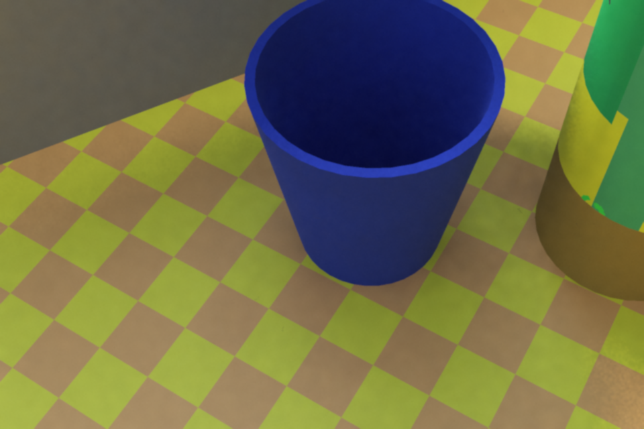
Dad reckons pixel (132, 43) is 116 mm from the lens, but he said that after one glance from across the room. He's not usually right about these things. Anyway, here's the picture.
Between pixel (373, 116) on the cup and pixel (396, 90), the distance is 15 mm.
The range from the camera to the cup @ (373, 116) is 281 mm.
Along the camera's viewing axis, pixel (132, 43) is 296 mm out.
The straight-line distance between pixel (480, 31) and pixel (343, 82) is 53 mm.
